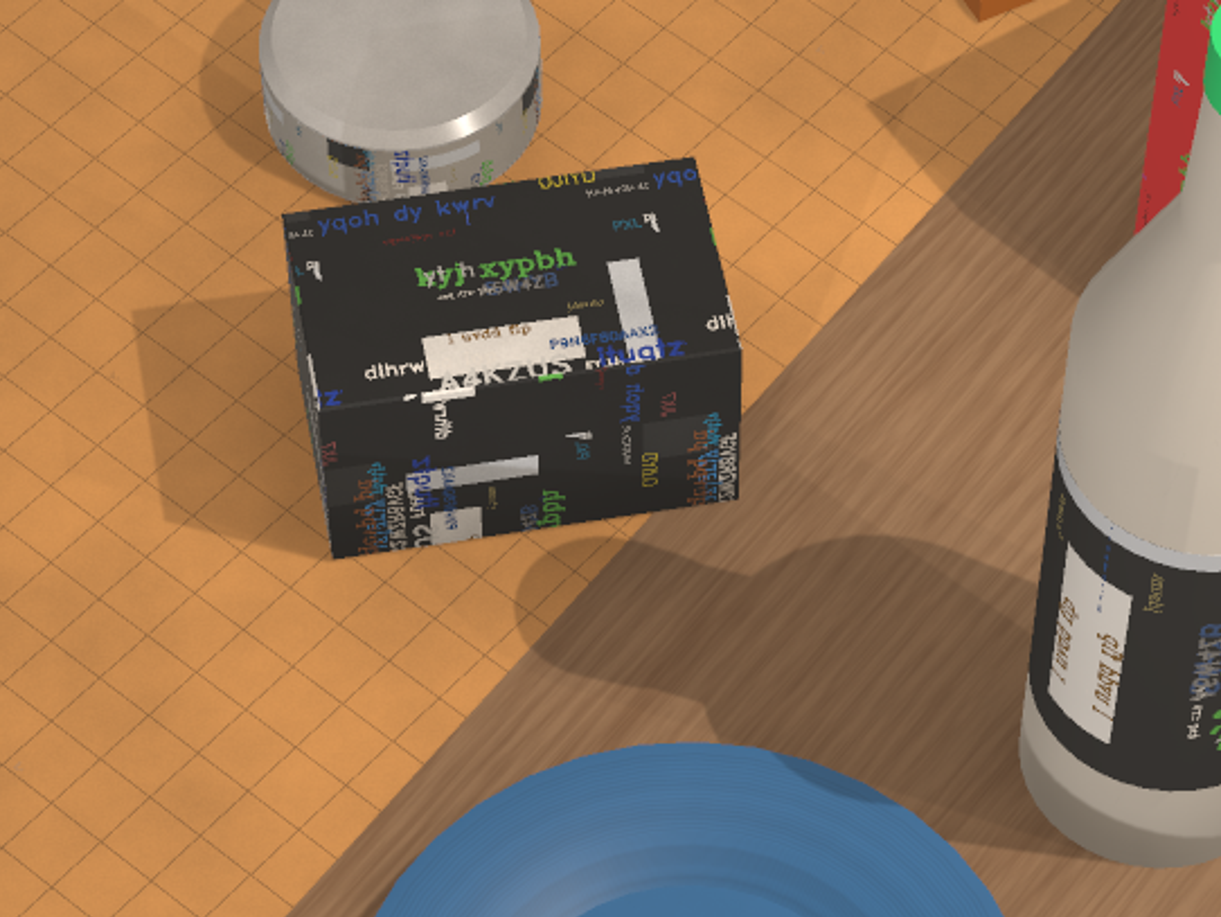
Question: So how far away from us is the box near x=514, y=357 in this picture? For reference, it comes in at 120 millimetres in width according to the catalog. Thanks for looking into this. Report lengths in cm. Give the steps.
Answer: Physical span = 12.0 cm (your figure)
Endpoints: (303, 387), (735, 323)
Span in the image = √((735 − 303)² + (387 − 323)²) = 437 px
Focal length ≈ 4620 px
Depth = focal length × physical span / span in the image = 4620 × 12.0 / 437 = 126.9 cm
